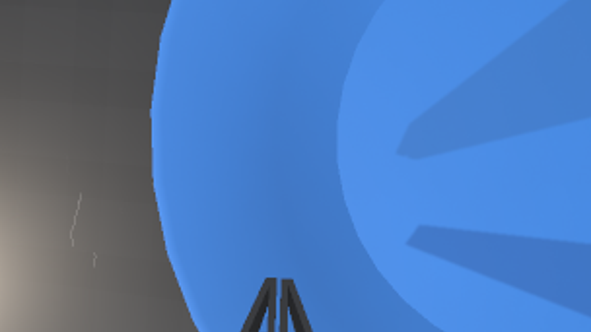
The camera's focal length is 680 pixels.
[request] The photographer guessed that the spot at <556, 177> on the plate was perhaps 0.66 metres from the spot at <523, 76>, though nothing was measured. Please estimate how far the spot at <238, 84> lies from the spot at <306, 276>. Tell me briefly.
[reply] I get 0.054 metres.
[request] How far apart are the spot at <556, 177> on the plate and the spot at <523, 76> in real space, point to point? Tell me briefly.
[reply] Close to 0.027 metres.
